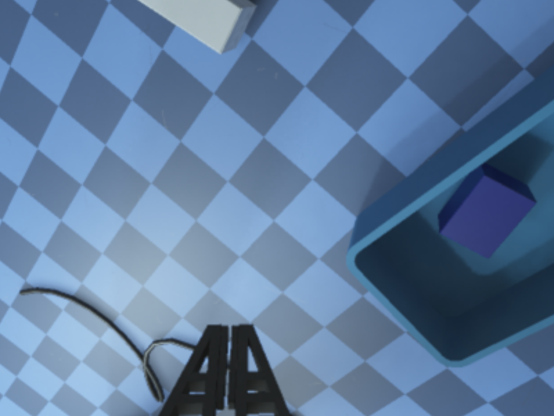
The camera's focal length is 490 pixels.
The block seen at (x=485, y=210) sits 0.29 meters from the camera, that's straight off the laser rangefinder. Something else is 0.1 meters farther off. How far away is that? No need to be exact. 0.39 meters
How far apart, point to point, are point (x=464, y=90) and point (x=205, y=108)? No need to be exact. approximately 0.17 meters
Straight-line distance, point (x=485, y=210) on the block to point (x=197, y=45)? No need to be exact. approximately 0.21 meters
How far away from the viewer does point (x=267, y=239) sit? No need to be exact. approximately 0.37 meters
